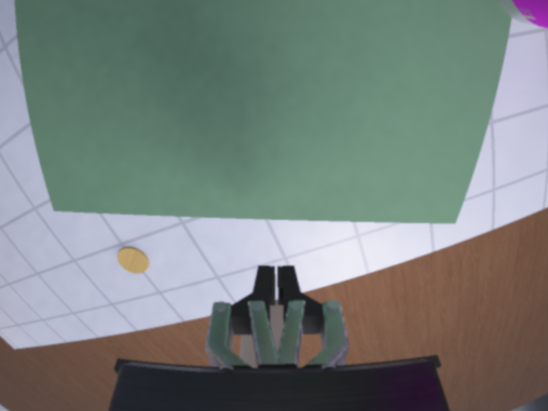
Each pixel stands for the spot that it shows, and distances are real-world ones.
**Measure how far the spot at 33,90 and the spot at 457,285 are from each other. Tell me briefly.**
Approximately 183.8 cm.

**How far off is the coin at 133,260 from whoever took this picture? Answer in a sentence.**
I'd estimate 21.7 cm.

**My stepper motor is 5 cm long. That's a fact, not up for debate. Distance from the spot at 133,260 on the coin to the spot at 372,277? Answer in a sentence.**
They're about 142.8 cm apart.

